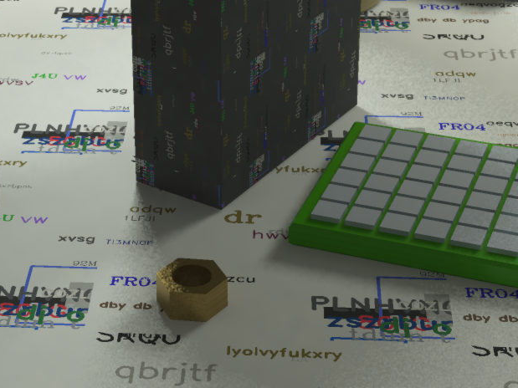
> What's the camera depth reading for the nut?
about 81.9 centimeters
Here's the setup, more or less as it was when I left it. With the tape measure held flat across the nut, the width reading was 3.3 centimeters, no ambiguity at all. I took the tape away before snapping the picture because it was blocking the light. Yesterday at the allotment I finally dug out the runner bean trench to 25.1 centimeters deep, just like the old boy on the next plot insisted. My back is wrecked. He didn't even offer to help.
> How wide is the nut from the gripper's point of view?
3.3 centimeters
